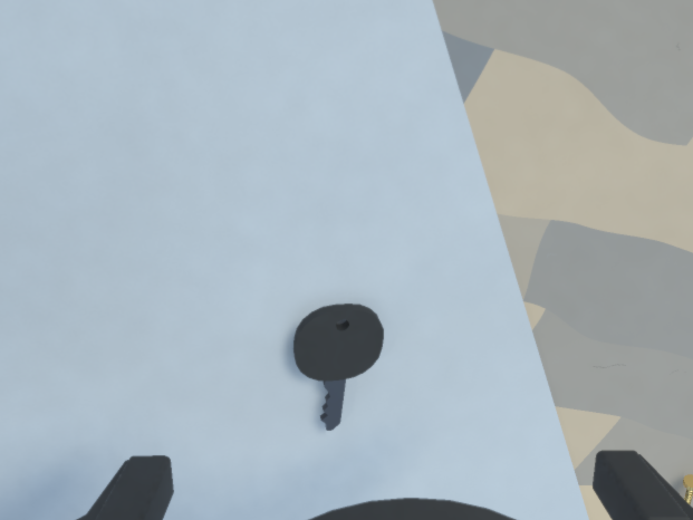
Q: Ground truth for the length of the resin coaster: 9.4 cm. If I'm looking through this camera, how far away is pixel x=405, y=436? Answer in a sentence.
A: The scene depth at pixel x=405, y=436 is 21.7 cm.
